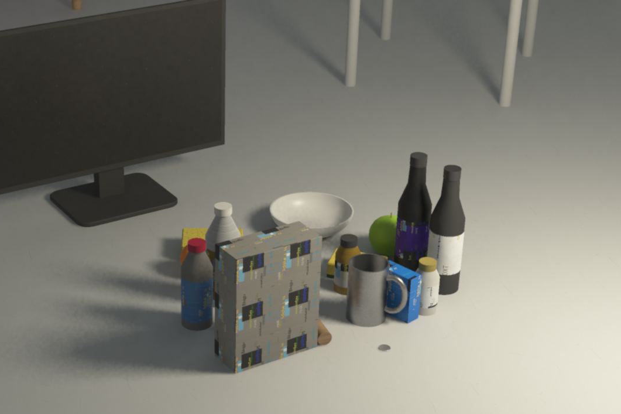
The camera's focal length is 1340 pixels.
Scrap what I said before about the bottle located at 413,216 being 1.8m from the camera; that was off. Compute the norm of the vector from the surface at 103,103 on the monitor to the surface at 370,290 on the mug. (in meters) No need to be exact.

0.7m

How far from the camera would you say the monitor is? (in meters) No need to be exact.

2.6m

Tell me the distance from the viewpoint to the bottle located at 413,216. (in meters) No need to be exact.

2.3m

